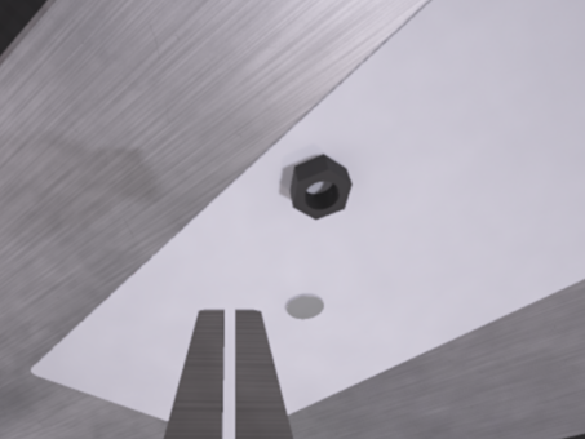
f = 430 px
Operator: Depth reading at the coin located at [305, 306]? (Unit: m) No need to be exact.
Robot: Around 0.28 m
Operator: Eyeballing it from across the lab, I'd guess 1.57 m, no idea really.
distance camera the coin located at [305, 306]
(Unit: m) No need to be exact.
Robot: Around 0.28 m
